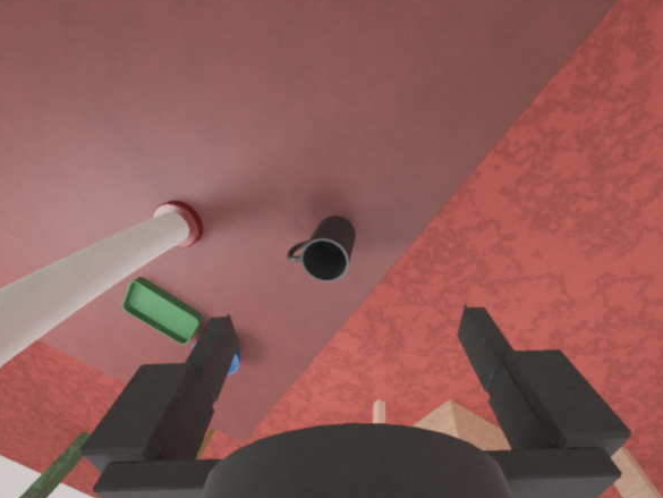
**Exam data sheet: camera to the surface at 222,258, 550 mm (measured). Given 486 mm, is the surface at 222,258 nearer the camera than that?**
No.

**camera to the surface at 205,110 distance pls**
The camera depth at the surface at 205,110 is 430 mm.

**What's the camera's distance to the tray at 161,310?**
The tray at 161,310 has a depth from the camera of 645 mm.

